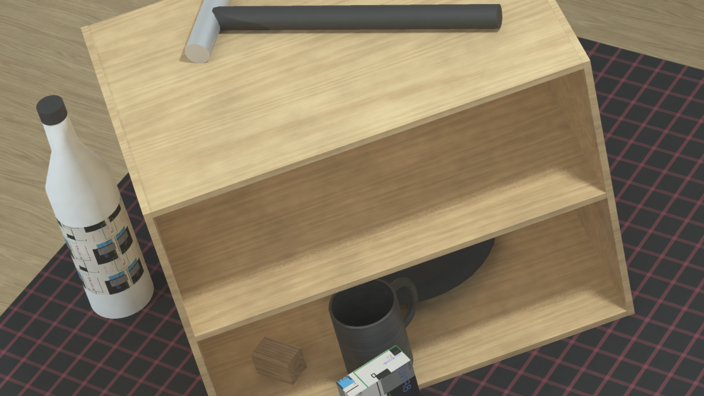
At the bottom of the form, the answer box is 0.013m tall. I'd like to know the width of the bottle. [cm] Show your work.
Distance ≈ 278.4 cm
Edges: (56, 218), (120, 193)
Span in pixels = √((120 − 56)² + (218 − 193)²) = 69 px
Focal length ≈ 2510 px
True span = distance × span in pixels / focal length = 278.4 × 69 / 2510 = 7.7 cm
